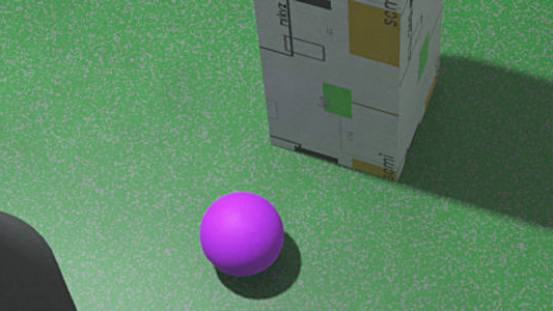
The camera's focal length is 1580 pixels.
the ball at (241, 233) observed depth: 77.8 cm
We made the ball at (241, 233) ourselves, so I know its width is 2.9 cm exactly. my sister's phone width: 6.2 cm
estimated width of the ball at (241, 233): 2.9 cm
